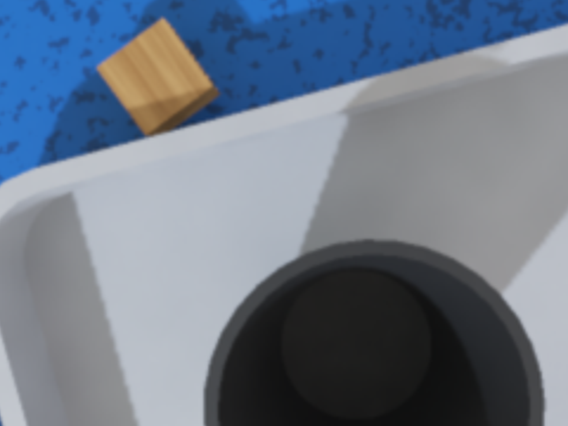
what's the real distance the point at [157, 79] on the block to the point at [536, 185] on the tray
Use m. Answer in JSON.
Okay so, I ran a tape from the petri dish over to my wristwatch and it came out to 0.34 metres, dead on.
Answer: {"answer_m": 0.109}
